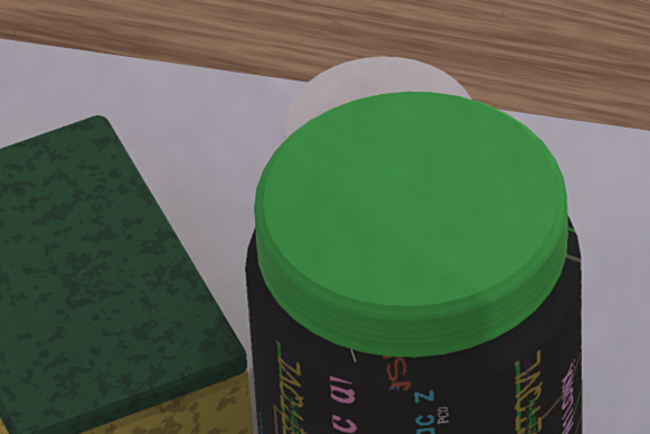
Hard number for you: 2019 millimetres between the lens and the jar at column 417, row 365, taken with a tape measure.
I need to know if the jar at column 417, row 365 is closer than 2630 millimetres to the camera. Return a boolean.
true
